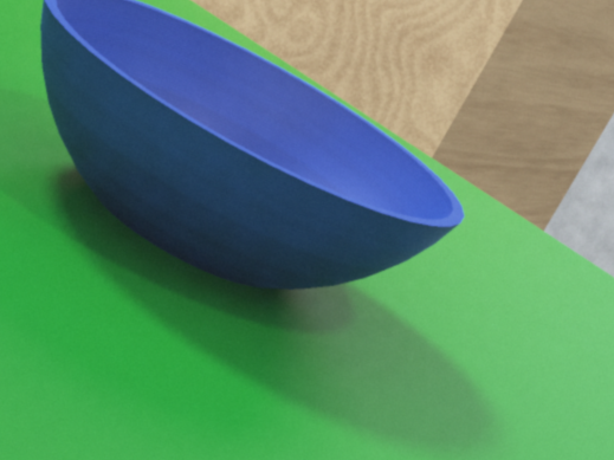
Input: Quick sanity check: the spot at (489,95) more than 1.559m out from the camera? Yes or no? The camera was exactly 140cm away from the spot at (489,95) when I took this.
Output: No.
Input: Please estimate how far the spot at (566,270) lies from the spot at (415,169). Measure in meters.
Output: 0.155
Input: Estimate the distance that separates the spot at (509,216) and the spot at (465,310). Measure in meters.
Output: 0.136
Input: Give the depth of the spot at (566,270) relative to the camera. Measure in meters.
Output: 0.601
